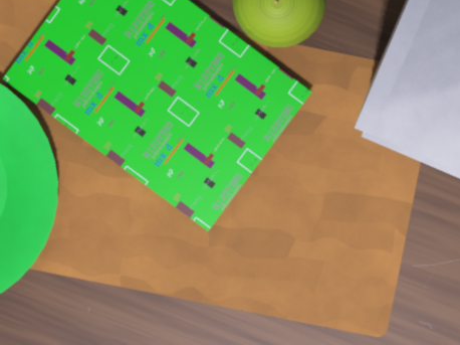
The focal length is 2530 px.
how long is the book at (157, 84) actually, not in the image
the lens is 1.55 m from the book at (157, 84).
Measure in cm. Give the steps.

Depth ≈ 155.0 cm (from the question)
Edge pixels: (54, 8), (259, 161)
Apparent span = √((259 - 54)² + (161 - 8)²) = 256 px
Physical span = depth × apparent span / focal length = 155.0 × 256 / 2530 = 15.7 cm
